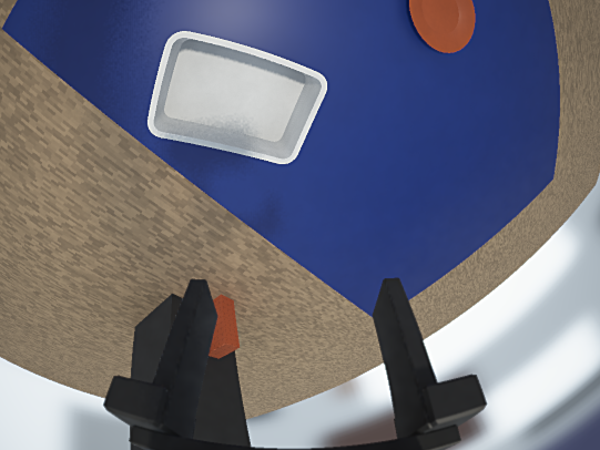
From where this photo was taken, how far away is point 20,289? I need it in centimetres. Roughly 111.1 cm.
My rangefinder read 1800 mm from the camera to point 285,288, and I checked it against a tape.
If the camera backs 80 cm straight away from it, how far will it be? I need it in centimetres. 260 cm.
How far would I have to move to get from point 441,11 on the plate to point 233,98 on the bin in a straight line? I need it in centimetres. Roughly 39 cm.
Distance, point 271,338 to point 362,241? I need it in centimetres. Roughly 195.3 cm.
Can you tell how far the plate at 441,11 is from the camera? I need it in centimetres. Roughly 30.1 cm.
